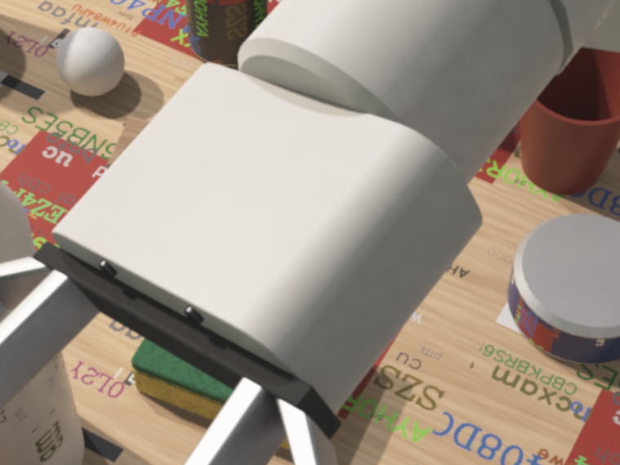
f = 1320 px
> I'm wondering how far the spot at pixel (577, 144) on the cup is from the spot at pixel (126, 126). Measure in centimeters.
27 cm.
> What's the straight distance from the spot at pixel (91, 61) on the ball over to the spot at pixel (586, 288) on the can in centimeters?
33.2 cm.
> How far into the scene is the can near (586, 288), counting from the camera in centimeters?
72.2 cm.
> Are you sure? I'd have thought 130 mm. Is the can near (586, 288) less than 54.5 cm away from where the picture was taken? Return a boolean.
False
